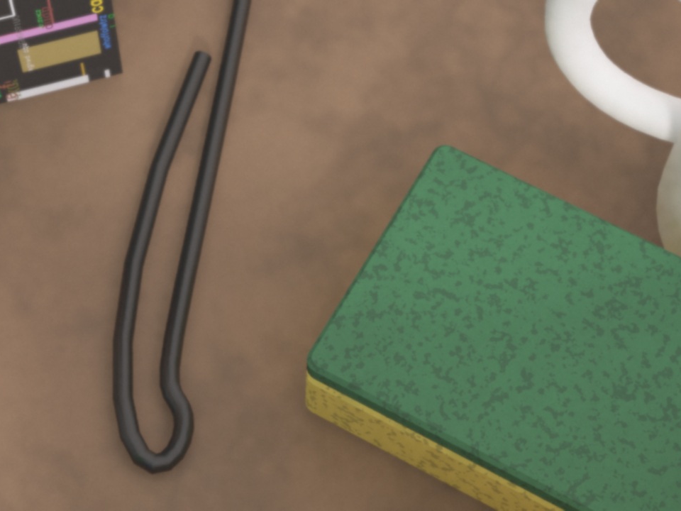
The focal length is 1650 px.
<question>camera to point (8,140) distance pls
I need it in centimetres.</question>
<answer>38.9cm.</answer>
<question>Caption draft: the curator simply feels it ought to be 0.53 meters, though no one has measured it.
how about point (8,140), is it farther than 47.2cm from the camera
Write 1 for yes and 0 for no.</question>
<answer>0</answer>
